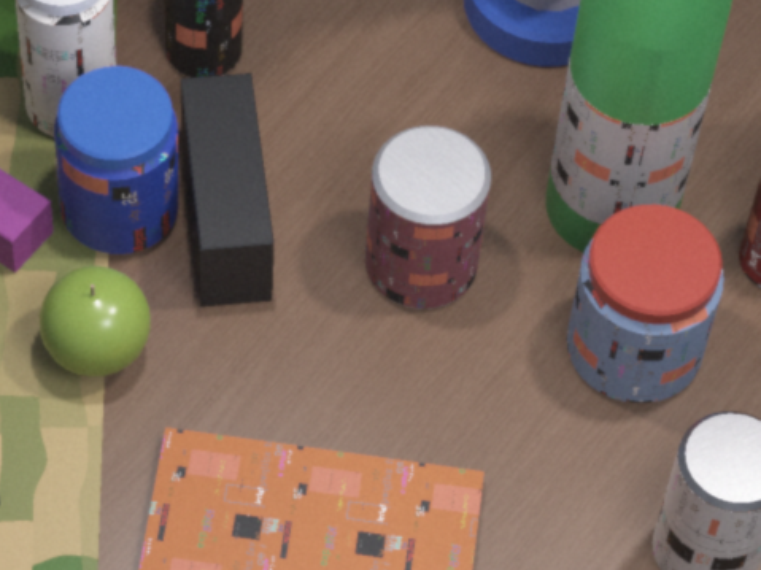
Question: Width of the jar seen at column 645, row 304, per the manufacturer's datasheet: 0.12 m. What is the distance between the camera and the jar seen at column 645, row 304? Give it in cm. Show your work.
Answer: Actual span ≈ 12.0 cm (given)
Endpoints: (576, 284), (712, 322)
Apparent span = sqrt((712 - 576)^2 + (322 - 284)^2) = 141 px
Focal length ≈ 2850 px
Distance from the camera = focal length * actual span / apparent span = 2850 * 12.0 / 141 = 242.6 cm
